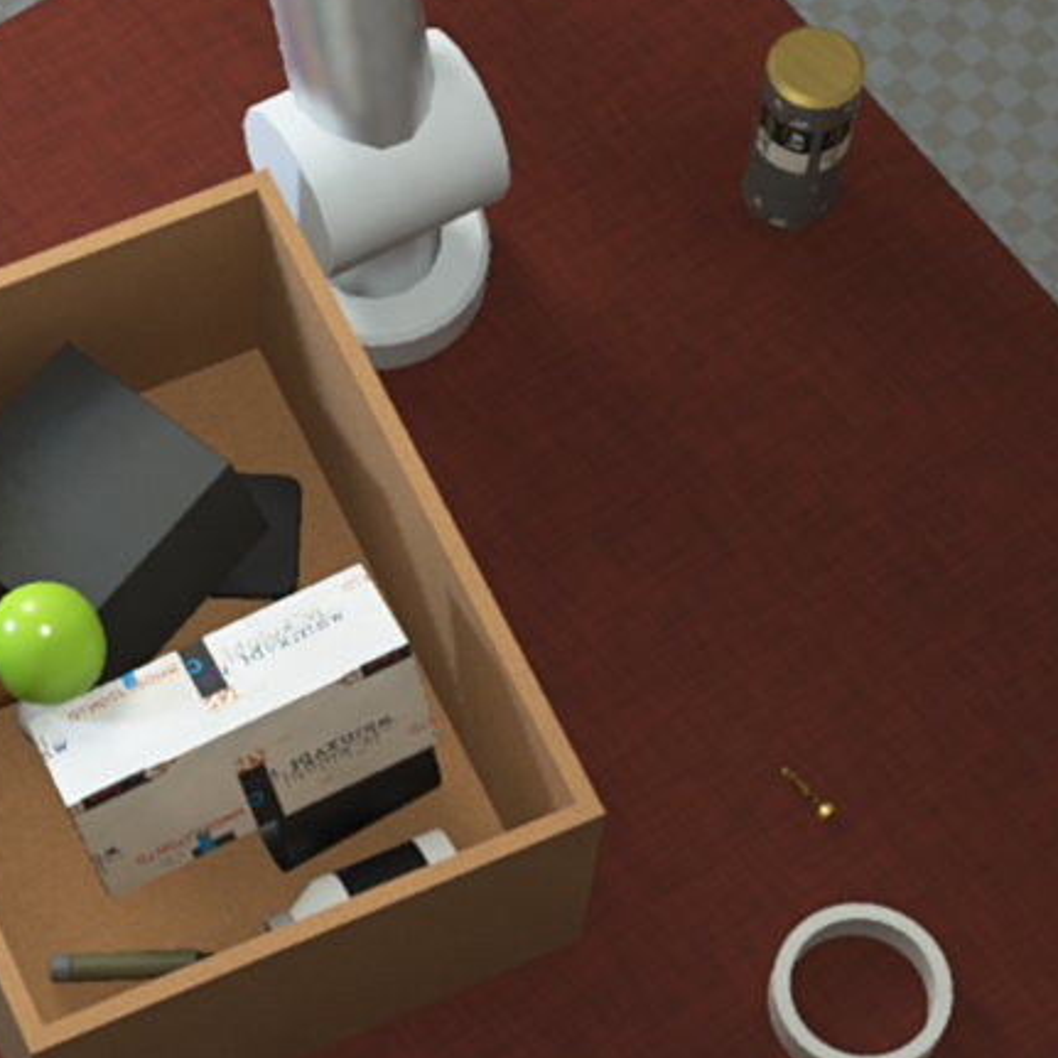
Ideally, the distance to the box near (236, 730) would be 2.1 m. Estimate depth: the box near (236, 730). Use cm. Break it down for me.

Physical span ≈ 18.6 cm
Opposite edges: (67, 811), (408, 649)
Span in pixels = √((408 − 67)² + (811 − 649)²) = 378 px
Focal length ≈ 3950 px
Distance from the camera = focal length × physical span / span in pixels = 3950 × 18.6 / 378 = 194.4 cm
